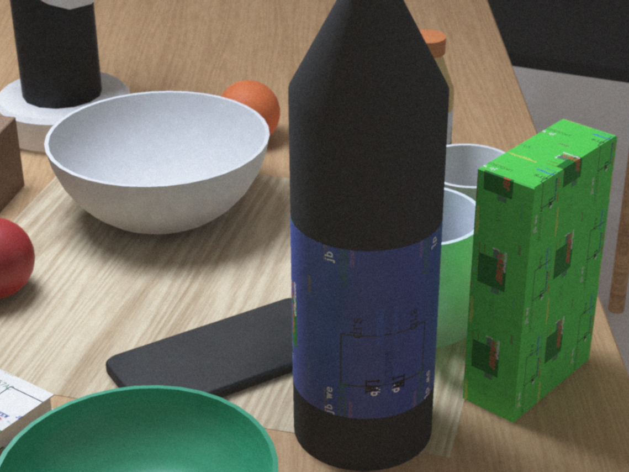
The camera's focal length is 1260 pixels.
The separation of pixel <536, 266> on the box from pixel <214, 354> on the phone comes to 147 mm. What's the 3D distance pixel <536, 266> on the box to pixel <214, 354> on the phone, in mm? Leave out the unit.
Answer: 147
